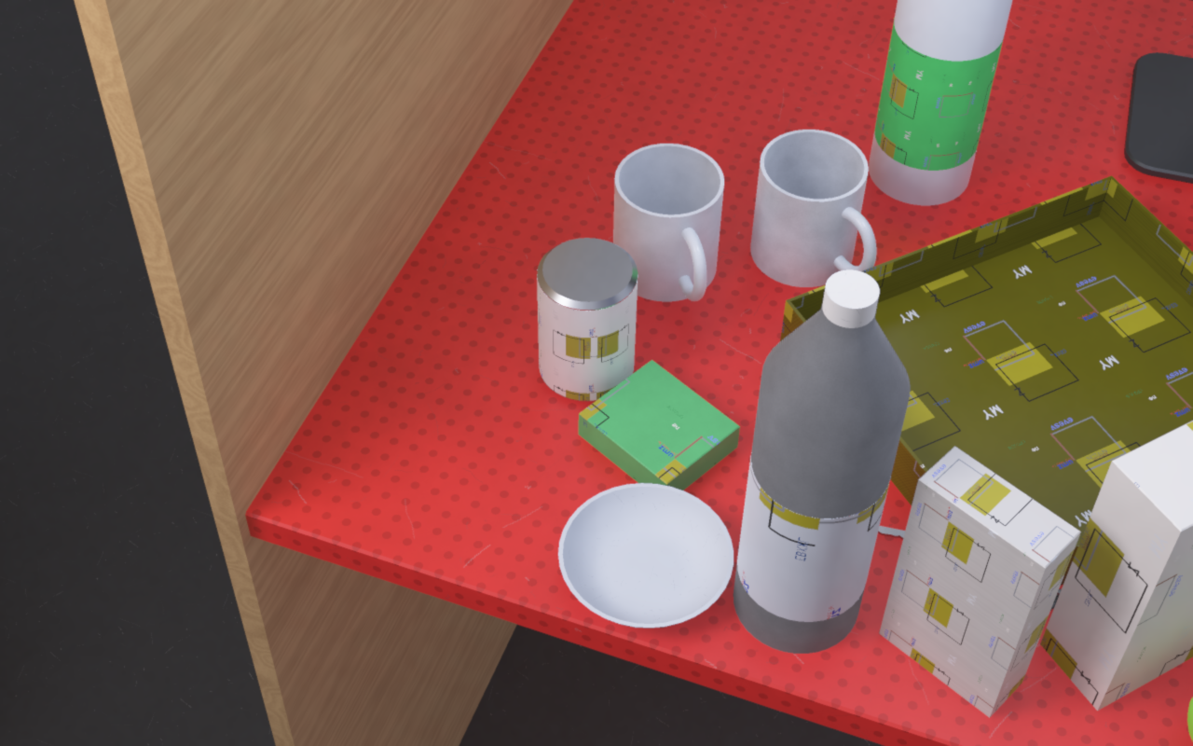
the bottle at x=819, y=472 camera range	98.8 centimeters
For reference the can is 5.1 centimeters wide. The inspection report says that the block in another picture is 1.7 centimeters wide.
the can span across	5.1 centimeters
